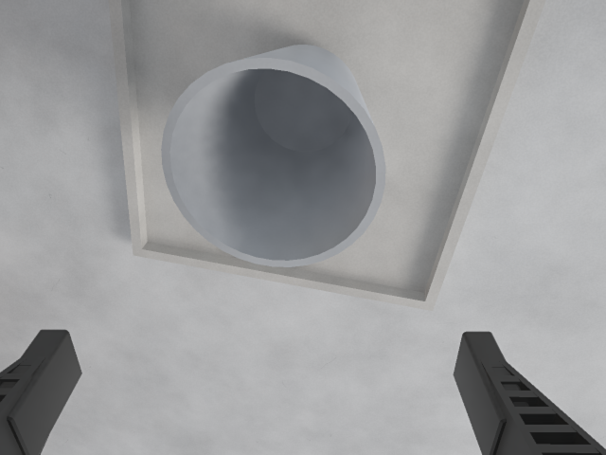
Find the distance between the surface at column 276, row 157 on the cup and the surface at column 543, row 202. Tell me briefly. Just about 13 centimeters.
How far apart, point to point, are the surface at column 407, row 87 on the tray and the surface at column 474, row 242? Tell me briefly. 9 centimeters or so.
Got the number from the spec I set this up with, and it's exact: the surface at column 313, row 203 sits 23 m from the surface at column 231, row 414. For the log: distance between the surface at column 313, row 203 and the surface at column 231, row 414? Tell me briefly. 23 m can't be right. It looks like about 23 centimeters.
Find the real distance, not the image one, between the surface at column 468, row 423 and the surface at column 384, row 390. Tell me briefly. My estimate is 6 centimeters.
